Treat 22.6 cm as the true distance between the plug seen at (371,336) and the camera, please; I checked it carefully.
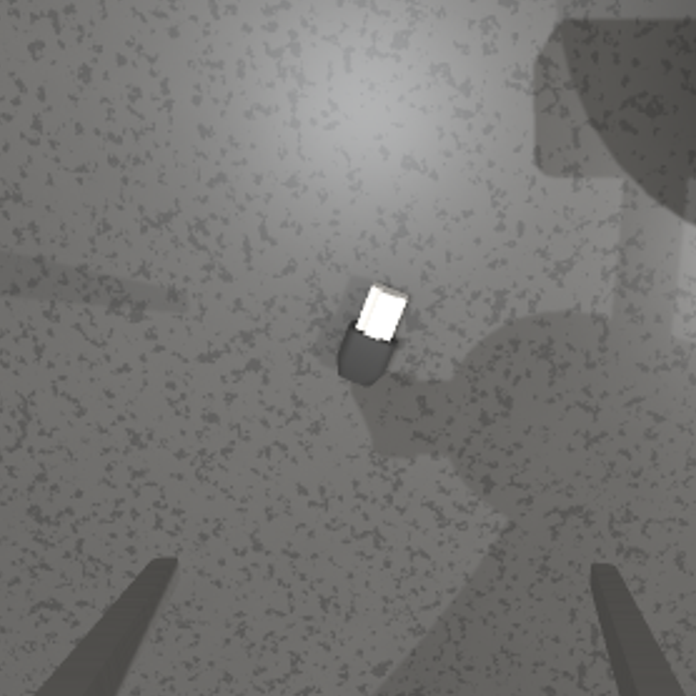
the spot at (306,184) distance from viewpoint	22.6 cm.
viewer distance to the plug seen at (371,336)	22.6 cm.
